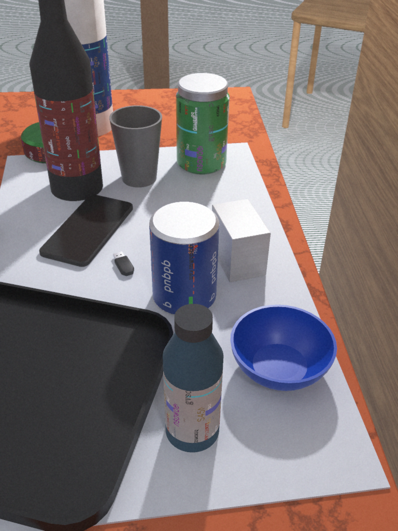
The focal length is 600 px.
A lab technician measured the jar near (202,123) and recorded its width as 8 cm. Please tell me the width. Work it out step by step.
Physical size: about 8.0 cm, as given
Answer: 8.0 cm
